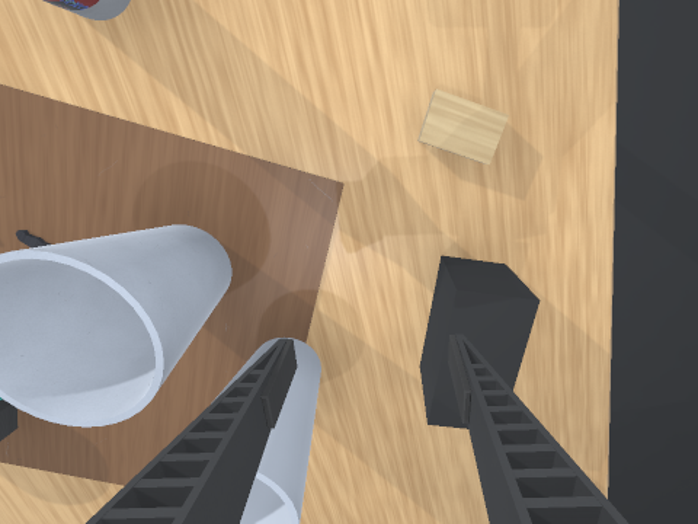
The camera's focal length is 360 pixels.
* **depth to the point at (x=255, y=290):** 23.3 cm
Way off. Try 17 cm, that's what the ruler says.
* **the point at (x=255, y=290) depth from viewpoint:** 17 cm
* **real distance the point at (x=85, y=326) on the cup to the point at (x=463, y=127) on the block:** 15.5 cm
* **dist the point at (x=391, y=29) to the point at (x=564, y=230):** 10.8 cm
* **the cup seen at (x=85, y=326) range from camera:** 14.1 cm
